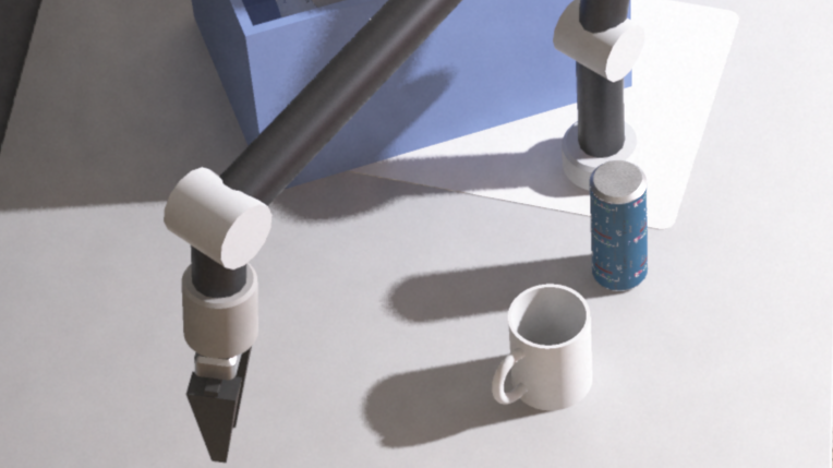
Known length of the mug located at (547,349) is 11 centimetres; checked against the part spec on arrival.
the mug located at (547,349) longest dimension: 11 centimetres
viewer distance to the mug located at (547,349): 270 centimetres
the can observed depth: 279 centimetres
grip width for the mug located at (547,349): 7 centimetres
